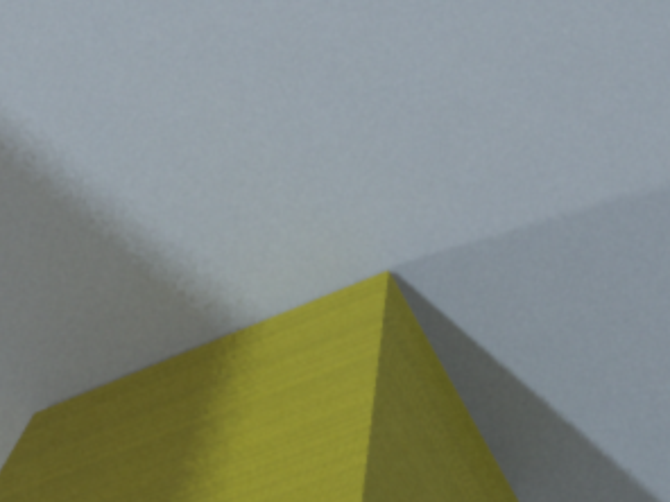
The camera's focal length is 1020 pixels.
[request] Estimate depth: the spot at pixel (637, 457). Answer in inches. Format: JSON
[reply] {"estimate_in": 6.9}
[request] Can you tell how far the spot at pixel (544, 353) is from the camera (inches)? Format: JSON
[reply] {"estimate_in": 6.5}
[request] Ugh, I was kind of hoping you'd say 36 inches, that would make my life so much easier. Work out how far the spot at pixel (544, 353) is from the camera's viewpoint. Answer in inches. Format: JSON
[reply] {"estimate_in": 6.5}
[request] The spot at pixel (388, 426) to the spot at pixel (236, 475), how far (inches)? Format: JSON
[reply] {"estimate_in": 0.8}
